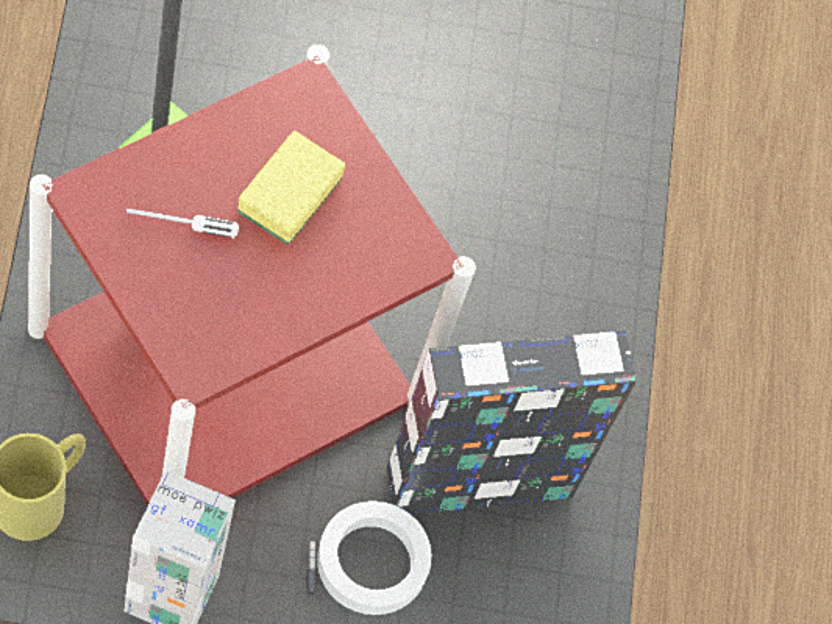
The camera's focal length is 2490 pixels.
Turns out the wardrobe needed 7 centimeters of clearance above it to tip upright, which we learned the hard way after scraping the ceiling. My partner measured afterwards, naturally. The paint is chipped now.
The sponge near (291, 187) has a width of 6 centimeters.
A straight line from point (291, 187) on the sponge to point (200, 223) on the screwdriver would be 9 centimeters long.
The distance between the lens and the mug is 244 centimeters.
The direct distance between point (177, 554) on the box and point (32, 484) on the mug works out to 28 centimeters.
